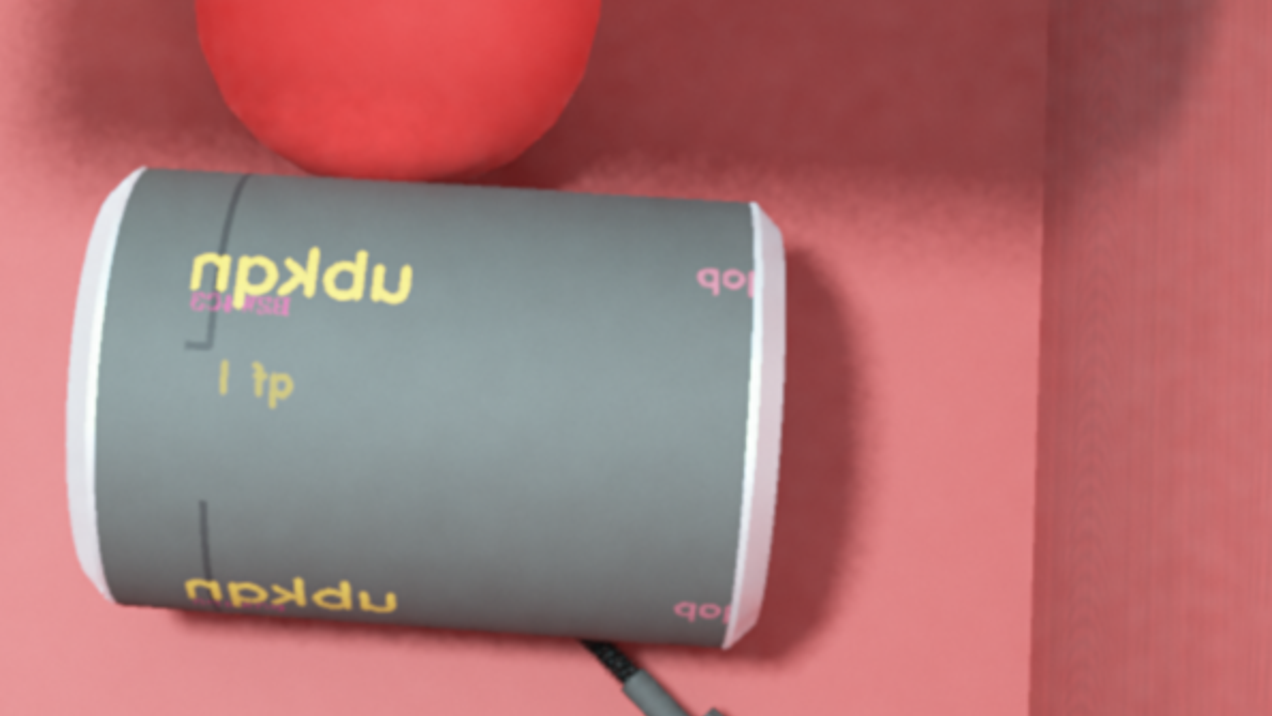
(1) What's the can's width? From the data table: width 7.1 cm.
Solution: 7.1 cm
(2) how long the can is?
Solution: 10.9 cm
